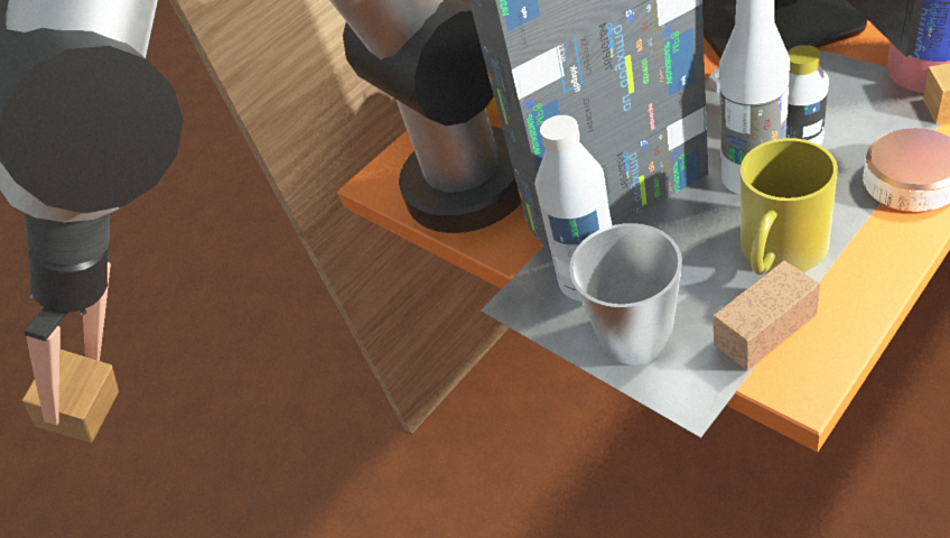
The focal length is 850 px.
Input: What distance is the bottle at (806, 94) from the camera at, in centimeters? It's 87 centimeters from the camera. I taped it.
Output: From what you told me, 87 centimeters.
